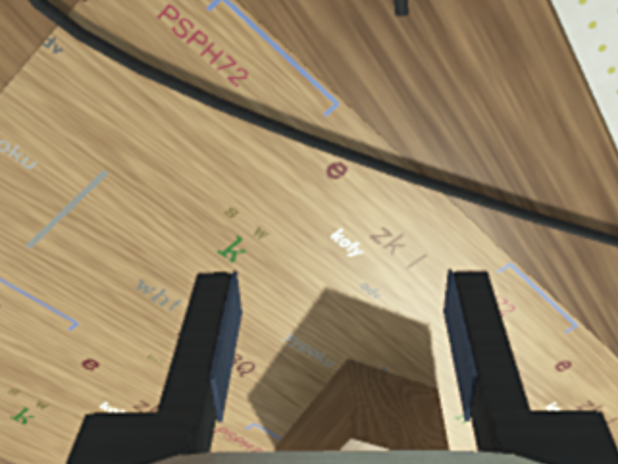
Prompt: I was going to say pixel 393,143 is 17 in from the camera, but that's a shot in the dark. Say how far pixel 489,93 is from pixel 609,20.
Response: 34.4 in.

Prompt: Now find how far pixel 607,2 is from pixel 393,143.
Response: 34.4 in.

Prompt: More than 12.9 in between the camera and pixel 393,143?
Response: No.

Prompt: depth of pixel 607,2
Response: 35.7 in.

